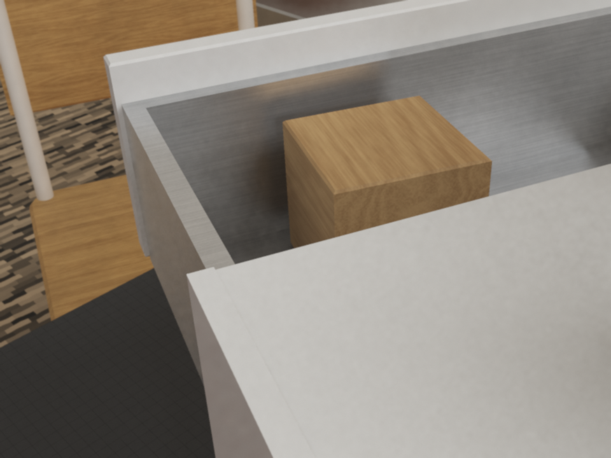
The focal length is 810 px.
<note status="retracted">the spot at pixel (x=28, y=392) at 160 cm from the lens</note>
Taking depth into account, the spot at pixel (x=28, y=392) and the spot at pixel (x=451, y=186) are 41 cm apart.
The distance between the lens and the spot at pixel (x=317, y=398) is 14.6 cm.
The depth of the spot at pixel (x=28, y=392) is 58.4 cm.
